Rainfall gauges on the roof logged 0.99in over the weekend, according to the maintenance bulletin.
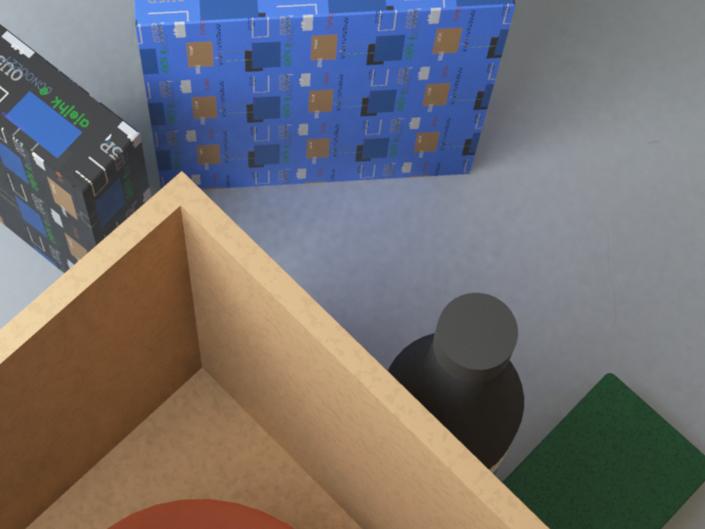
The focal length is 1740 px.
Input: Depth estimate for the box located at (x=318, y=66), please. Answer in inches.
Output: 30.9in
